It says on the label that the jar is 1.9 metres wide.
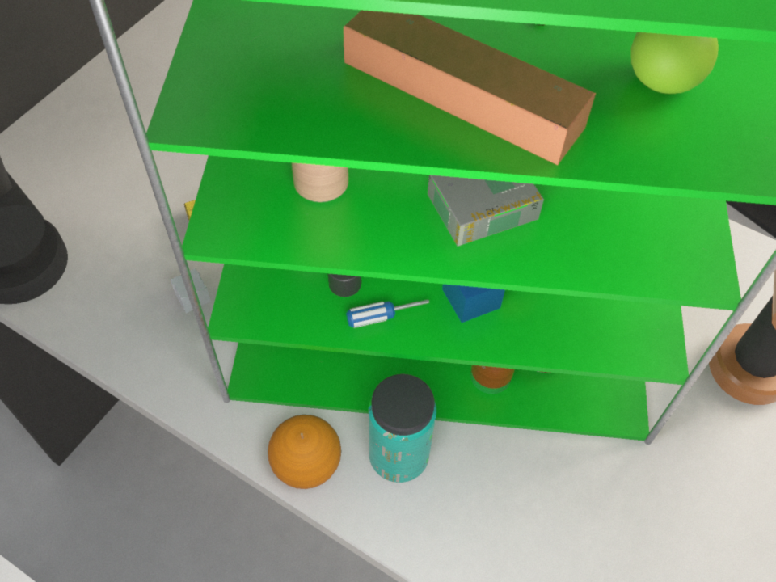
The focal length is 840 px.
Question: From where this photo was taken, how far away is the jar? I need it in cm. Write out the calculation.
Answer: 1.9 metres can't be right, so I'll go by the picture.
Physical size ≈ 6.8 cm
Opposite edges: (369, 428), (433, 428)
Size in the image = 433 − 369 = 64 px
Depth = focal length × physical size ÷ size in the image = 840 × 6.8 ÷ 64 = 89.2 cm
